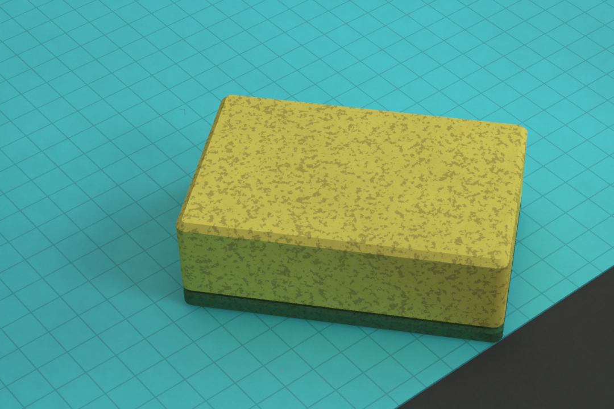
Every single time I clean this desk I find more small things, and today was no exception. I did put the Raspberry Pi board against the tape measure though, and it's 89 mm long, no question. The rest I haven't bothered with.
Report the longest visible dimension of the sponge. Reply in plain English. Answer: around 103 mm
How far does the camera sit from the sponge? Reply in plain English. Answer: The depth is 480 mm.
